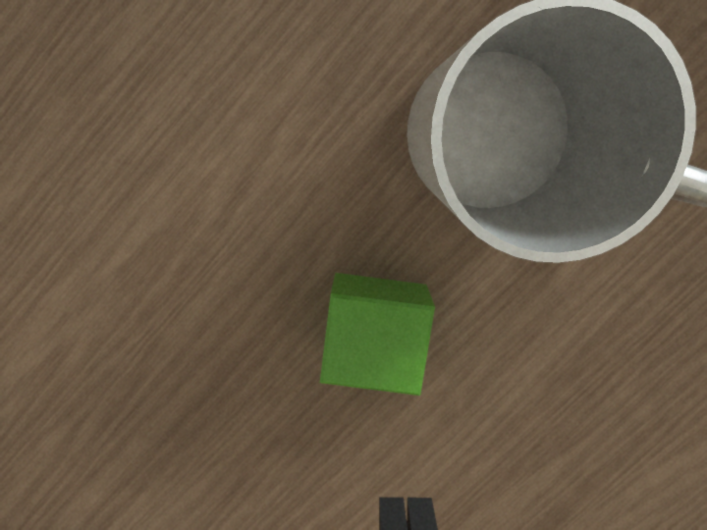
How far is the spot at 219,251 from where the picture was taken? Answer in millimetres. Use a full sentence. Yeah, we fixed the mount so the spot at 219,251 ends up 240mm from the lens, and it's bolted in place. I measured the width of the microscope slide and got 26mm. The range from the camera to the spot at 219,251 is 240 mm.
